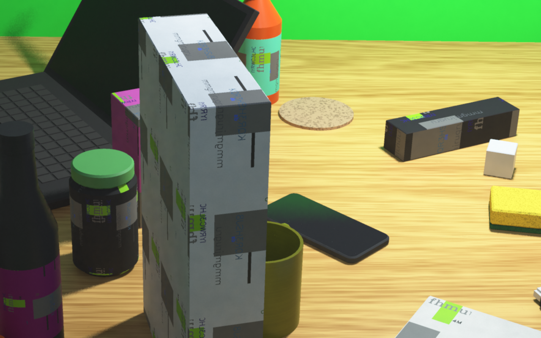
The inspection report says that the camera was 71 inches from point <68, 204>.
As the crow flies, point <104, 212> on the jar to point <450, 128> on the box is 27 inches.
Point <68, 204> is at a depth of 71 inches.
